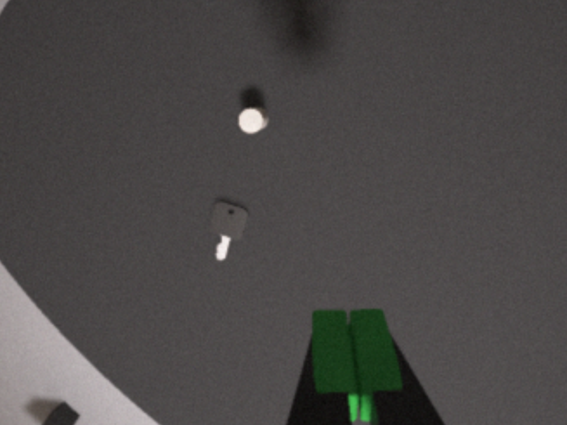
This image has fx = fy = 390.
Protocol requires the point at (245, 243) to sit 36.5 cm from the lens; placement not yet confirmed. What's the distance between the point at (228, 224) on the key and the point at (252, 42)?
My estimate is 12 cm.
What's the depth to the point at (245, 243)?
Approximately 27.1 cm.
